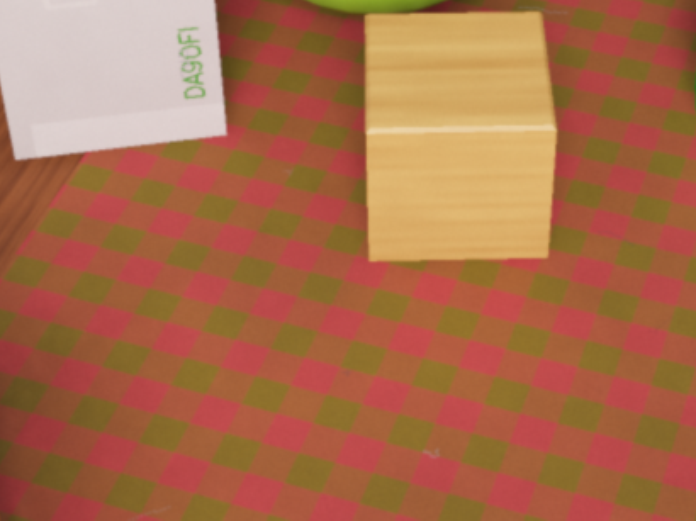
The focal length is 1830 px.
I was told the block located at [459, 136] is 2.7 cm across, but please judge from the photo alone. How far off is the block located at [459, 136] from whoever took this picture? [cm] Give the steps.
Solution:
Real span: about 3.7 cm
Endpoints: (366, 137), (555, 134)
Span in pixels = sqrt((555 - 366)^2 + (137 - 134)^2) = 189 px
Distance = focal length * real span / span in pixels = 1830 * 3.7 / 189 = 35.8 cm
